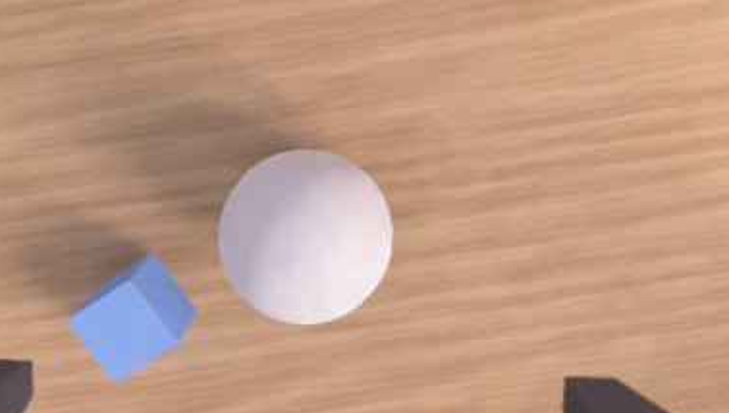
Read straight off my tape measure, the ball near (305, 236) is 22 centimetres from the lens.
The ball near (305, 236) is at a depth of 22 centimetres.
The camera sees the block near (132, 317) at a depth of 25 centimetres.
